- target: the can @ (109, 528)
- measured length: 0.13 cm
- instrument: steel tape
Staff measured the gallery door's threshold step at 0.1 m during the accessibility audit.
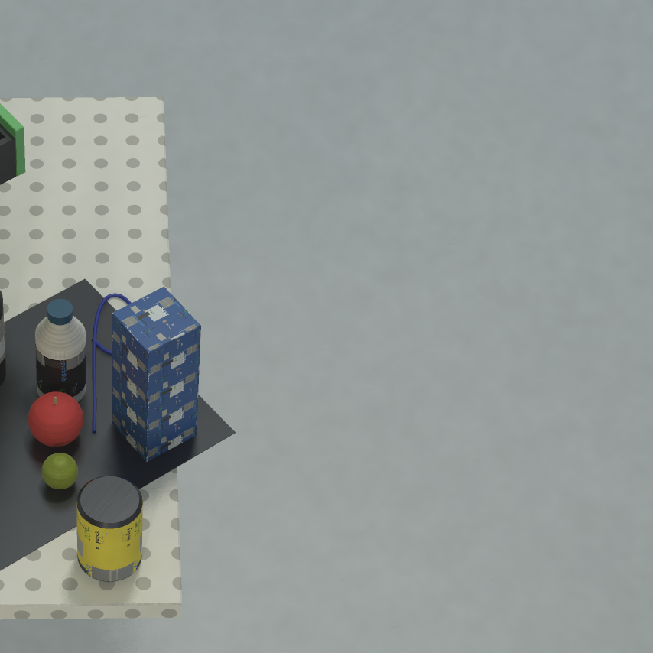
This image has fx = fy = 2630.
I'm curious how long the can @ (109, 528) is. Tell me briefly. 0.13 cm can't be right. It looks like about 0.13 m.
